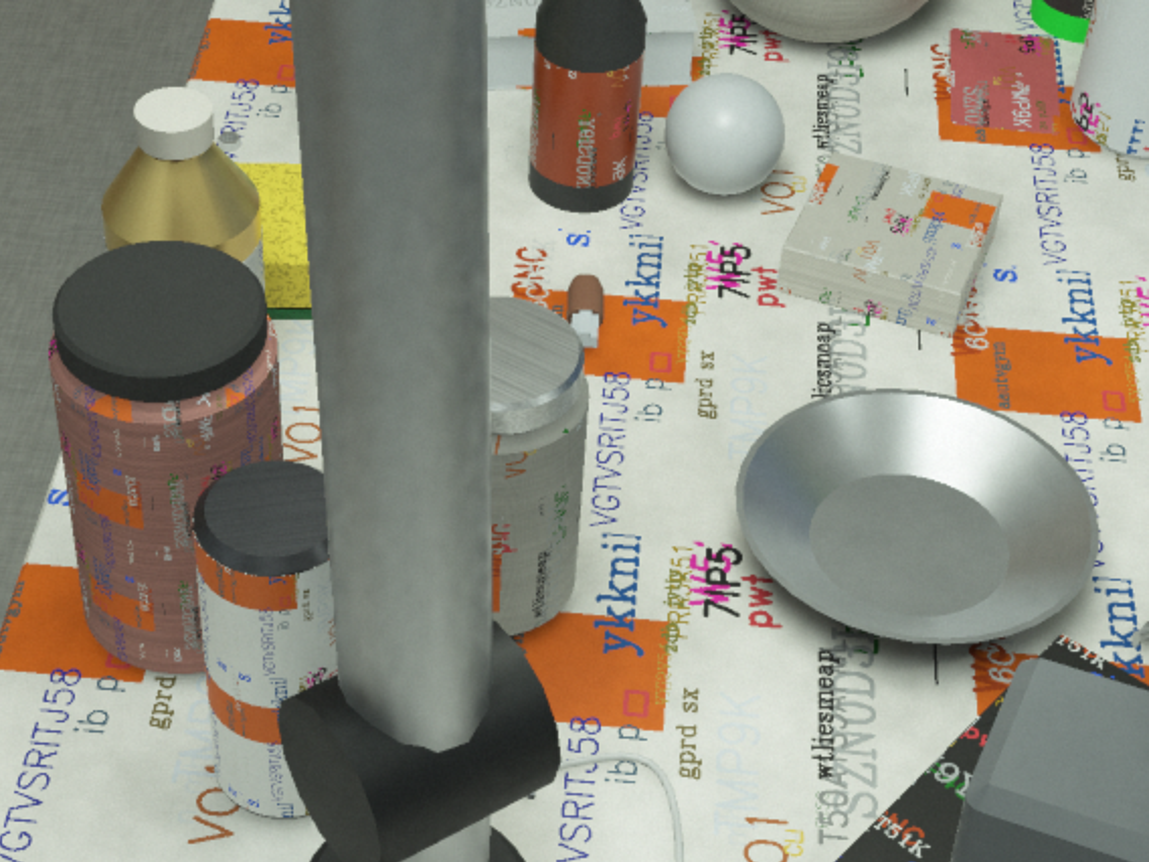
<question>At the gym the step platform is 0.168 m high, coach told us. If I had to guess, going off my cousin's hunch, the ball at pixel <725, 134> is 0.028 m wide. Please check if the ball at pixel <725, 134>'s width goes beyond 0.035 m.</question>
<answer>yes</answer>
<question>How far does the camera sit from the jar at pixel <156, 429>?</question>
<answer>0.788 m</answer>
